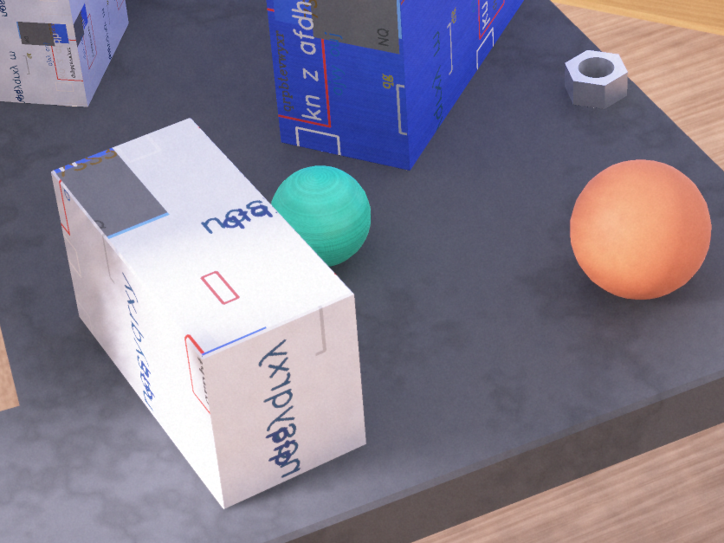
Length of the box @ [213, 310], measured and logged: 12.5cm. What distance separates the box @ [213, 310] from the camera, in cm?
61cm
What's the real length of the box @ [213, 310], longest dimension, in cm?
12.5cm
